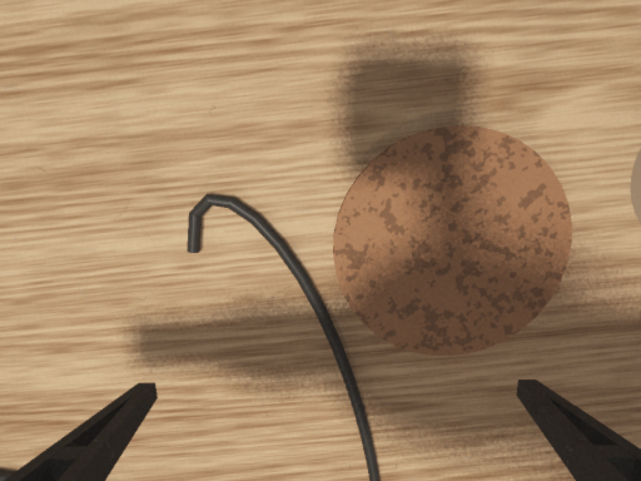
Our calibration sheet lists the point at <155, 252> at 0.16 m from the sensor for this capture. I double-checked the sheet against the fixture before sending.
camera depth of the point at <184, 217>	0.156 m.
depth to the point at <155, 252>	0.16 m.
